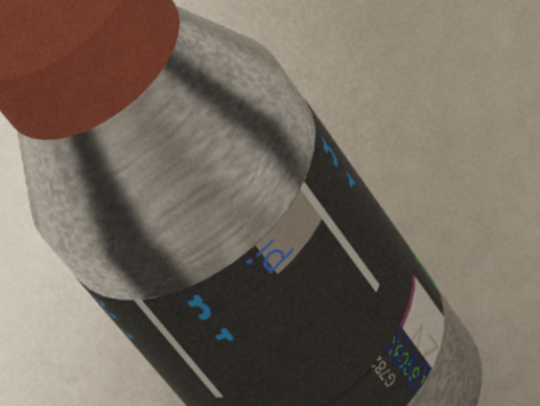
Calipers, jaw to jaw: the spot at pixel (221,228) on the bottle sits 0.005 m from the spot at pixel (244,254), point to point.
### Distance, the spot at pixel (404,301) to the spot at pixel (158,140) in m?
I get 0.044 m.

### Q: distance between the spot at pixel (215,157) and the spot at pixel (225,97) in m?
0.007 m

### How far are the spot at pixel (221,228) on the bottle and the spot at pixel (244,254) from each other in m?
It comes to 0.005 m.

